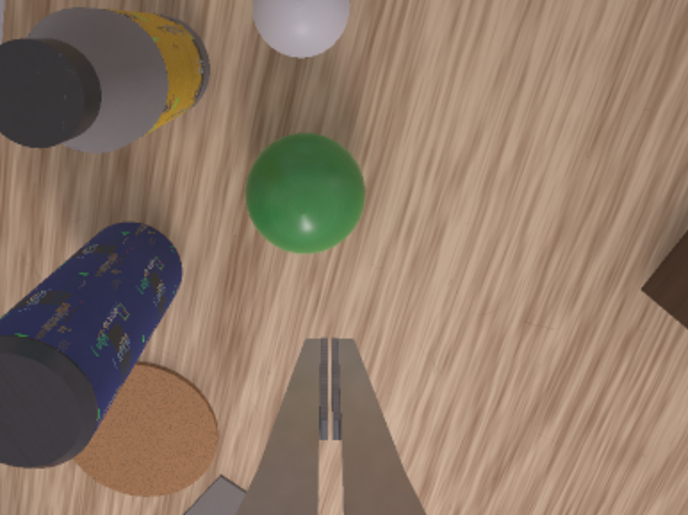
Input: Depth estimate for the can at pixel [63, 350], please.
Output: Roughly 19.8 centimeters.
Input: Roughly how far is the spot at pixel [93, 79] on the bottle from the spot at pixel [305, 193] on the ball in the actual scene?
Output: Roughly 10.5 centimeters.
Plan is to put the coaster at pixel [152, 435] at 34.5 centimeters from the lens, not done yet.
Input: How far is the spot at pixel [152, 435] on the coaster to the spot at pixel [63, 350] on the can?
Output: Roughly 17.9 centimeters.
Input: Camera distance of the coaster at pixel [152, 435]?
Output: Roughly 35.9 centimeters.
